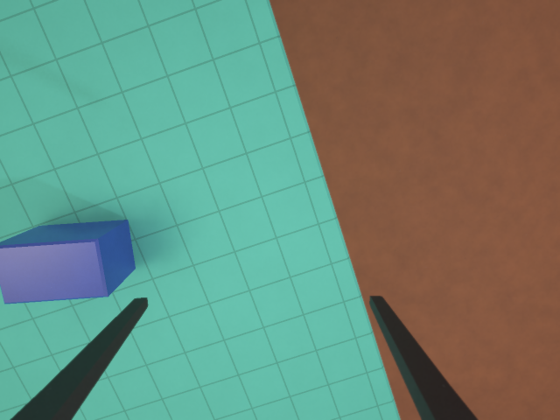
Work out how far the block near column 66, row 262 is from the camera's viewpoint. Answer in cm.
22.5 cm
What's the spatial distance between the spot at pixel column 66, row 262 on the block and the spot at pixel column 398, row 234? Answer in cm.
109.1 cm
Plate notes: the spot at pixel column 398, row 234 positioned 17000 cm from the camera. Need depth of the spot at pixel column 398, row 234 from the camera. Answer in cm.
Roughly 119.2 cm. The 17000 cm figure must have the wrong number or unit.
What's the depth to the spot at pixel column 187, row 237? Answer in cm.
27.7 cm
